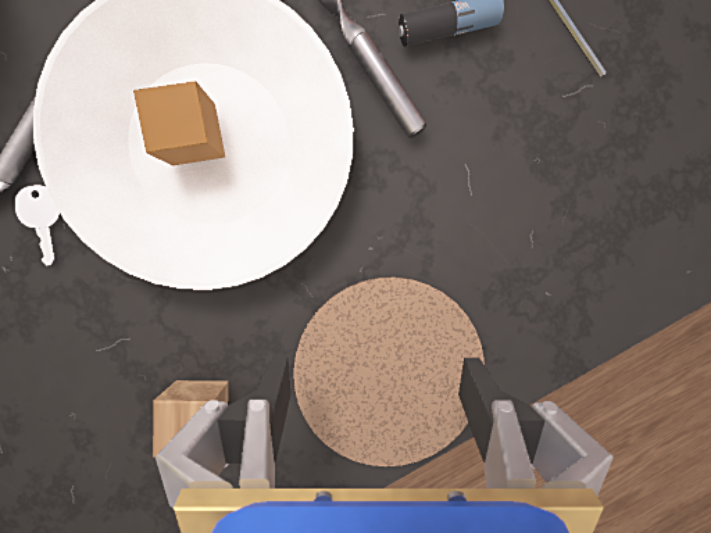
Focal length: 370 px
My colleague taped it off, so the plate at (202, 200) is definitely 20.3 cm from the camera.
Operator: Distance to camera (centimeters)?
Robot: 20.3
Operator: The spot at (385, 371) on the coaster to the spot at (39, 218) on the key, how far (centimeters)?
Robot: 20.7
